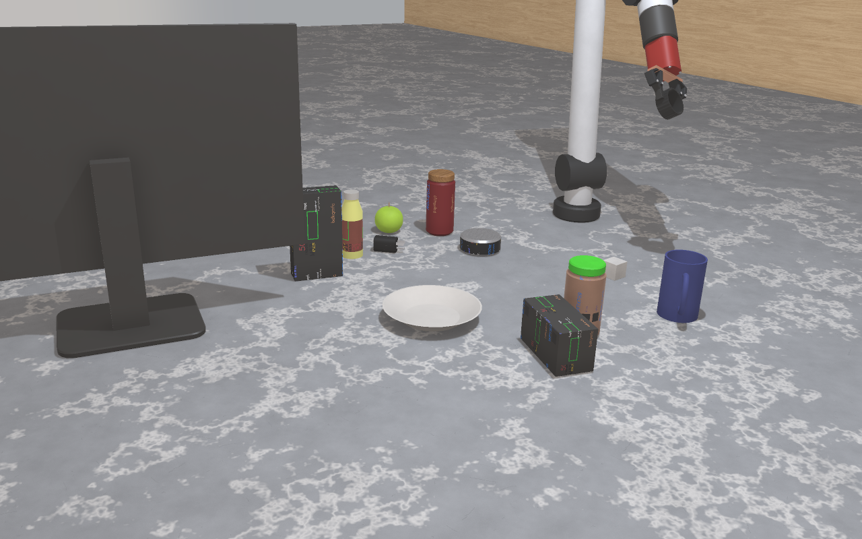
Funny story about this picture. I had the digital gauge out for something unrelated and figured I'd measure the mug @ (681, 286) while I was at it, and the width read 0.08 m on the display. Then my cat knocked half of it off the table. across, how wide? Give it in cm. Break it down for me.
Physical size ≈ 8.0 cm (as stated)
So the width is 8.0 cm.
